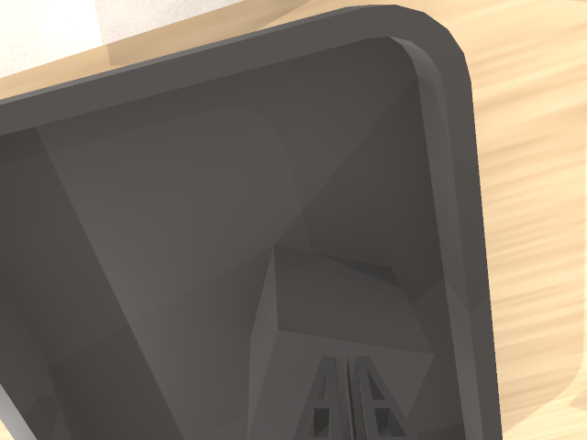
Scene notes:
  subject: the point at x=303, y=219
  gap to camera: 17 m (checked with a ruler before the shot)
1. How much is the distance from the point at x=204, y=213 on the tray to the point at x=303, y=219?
~3 cm
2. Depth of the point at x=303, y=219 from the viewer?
Roughly 17 cm. The 17 m figure must have the wrong number or unit.
